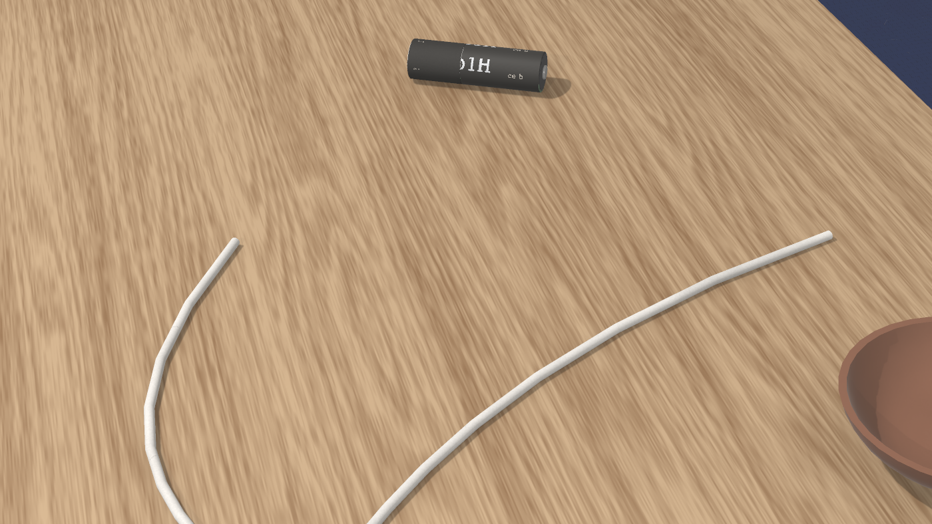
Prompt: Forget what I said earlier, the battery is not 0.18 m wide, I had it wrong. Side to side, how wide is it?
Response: 0.02 m.

